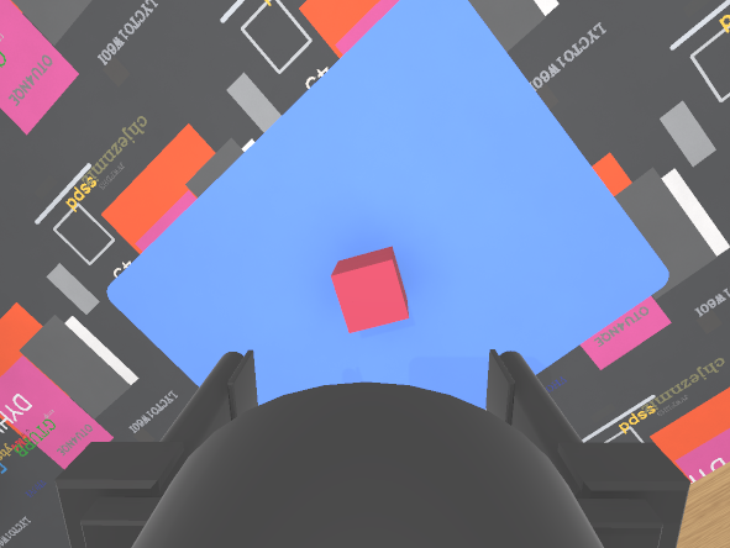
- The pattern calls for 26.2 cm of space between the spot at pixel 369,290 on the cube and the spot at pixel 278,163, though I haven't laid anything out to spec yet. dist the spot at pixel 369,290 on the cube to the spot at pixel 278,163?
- 9.3 cm
